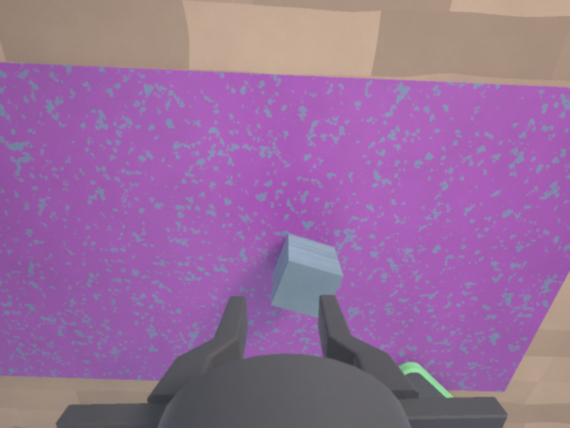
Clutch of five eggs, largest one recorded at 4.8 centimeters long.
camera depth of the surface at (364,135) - 14.2 centimeters
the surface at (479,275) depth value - 17.6 centimeters
